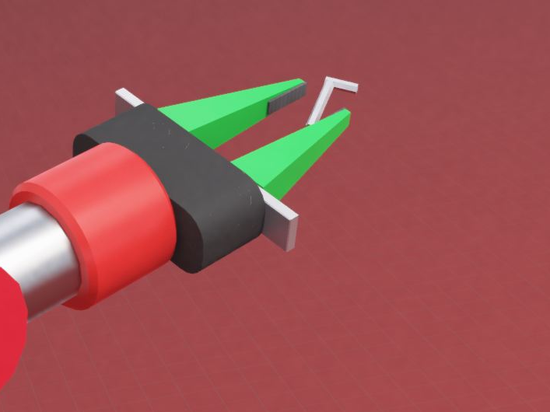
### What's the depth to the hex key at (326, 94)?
77.2 cm

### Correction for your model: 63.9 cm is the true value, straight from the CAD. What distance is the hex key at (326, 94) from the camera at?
63.9 cm

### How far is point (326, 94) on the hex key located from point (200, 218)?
11.3 cm

